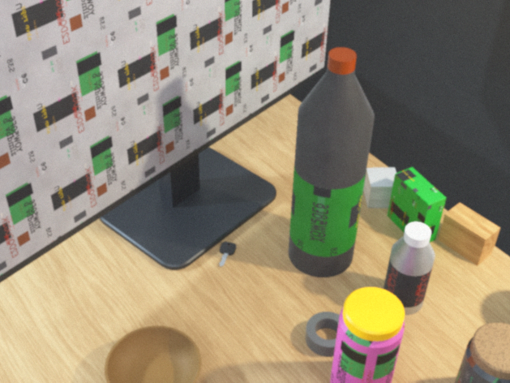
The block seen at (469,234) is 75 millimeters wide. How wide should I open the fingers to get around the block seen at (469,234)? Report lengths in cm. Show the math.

Actual size = 7.5 cm (from the question)
No estimate is needed, so the answer is 7.5 cm.
